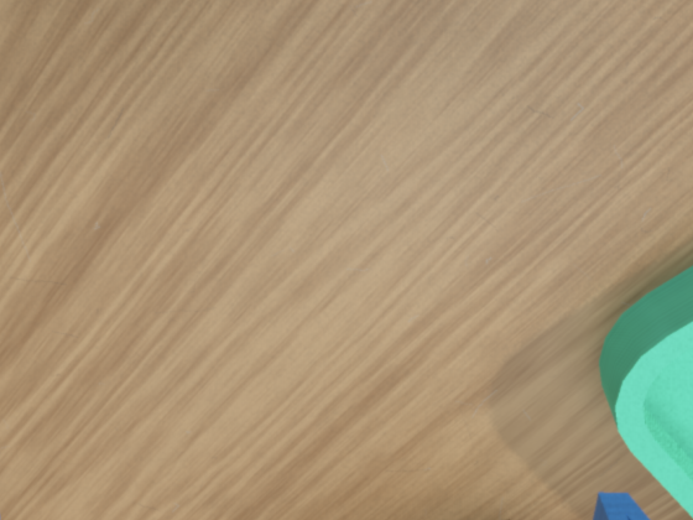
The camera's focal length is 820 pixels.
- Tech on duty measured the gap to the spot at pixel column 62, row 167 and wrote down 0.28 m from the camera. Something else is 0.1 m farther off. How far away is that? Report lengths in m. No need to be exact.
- 0.38 m
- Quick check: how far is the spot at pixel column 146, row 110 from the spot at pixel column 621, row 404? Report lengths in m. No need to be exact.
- 0.19 m
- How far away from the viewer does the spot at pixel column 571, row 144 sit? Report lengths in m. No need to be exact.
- 0.27 m
